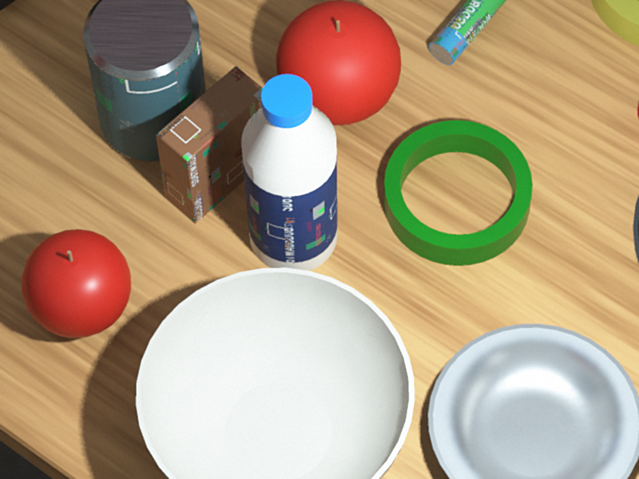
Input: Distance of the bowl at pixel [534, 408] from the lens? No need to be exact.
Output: 1.4 metres
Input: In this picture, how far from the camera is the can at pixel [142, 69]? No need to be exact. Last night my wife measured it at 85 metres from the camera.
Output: That 85 metres doesn't fit this picture. I'd estimate 1.4 metres.
